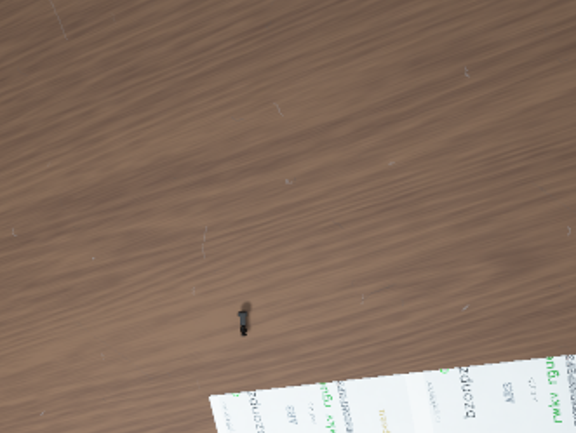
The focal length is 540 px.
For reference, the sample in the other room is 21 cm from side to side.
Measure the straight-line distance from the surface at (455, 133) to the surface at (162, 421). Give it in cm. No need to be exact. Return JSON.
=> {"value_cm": 34}
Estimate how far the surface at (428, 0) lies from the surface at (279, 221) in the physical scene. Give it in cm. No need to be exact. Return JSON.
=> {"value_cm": 18}
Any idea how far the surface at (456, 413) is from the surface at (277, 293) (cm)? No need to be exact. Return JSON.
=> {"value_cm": 17}
